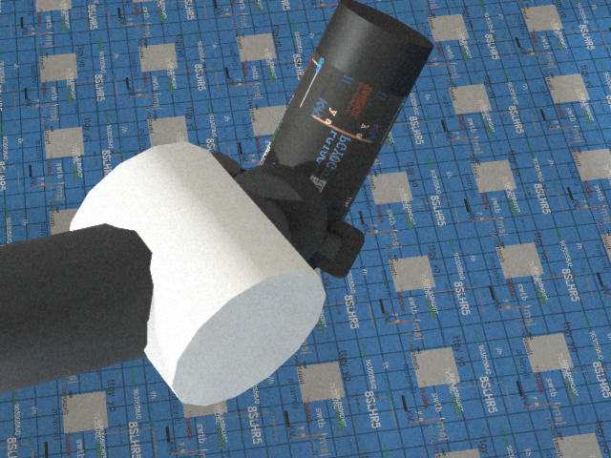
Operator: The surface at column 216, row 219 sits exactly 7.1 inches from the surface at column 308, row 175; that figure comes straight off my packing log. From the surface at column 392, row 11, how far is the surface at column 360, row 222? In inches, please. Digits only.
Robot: 15.1
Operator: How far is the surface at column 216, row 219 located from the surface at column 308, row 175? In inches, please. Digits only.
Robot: 7.1
